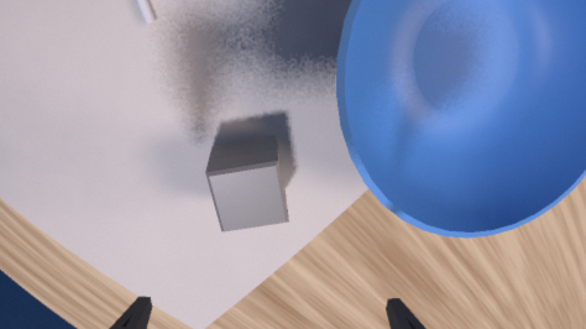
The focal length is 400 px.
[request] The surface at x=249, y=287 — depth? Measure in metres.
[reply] 0.226
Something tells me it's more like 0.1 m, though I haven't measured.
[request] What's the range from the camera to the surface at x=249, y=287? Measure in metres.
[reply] 0.226
